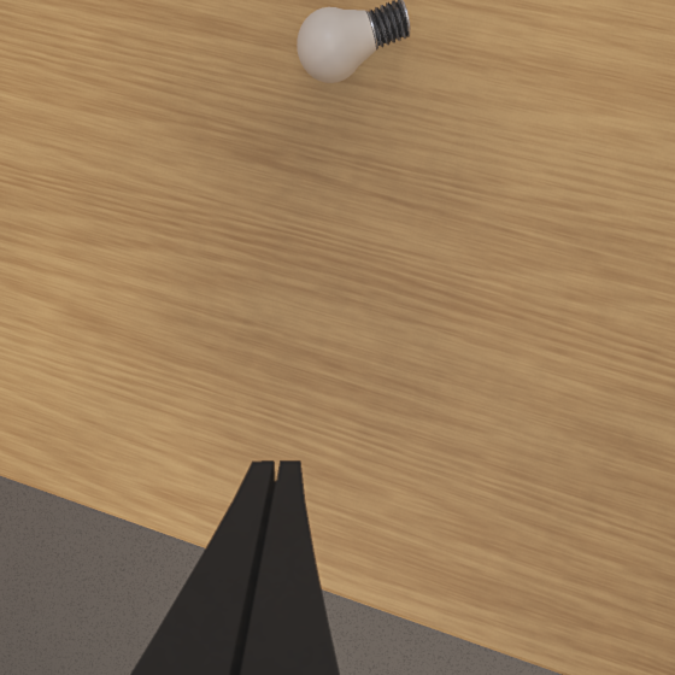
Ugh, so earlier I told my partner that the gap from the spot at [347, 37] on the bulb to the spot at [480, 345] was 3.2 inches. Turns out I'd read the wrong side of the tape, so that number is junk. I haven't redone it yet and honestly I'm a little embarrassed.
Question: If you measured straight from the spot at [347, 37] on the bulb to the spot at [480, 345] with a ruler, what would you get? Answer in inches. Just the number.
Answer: 4.8

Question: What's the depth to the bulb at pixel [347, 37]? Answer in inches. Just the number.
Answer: 7.6

